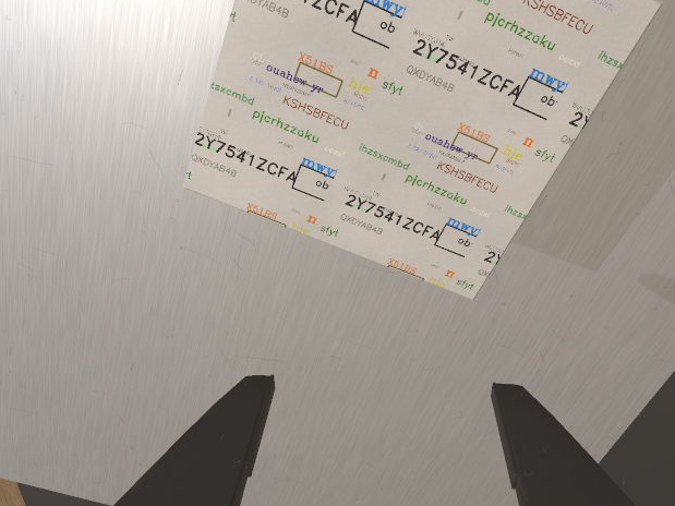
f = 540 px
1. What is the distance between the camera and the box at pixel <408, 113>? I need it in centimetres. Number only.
17.2
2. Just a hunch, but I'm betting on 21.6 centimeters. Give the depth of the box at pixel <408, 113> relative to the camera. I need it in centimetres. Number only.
17.2
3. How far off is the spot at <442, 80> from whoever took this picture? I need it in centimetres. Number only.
16.6
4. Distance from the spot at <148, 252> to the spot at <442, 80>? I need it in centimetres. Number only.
19
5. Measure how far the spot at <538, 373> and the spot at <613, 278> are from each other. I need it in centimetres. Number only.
7.2
